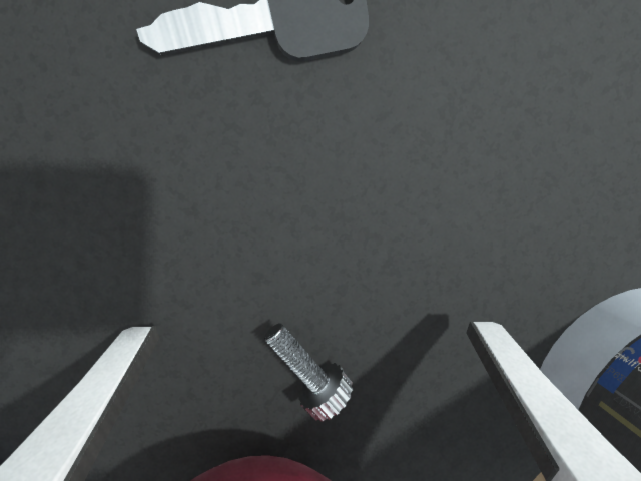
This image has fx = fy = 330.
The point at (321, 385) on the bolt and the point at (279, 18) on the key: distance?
The vector from the point at (321, 385) on the bolt to the point at (279, 18) on the key has a length of 8.7 cm.

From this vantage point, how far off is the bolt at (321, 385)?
The camera sees the bolt at (321, 385) at a depth of 8.5 cm.

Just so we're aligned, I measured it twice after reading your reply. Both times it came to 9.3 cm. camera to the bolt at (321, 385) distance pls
In camera coordinates, the bolt at (321, 385) has a depth of 9.3 cm.

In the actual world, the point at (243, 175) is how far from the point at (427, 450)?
From the point at (243, 175) to the point at (427, 450) it is 11.4 cm.

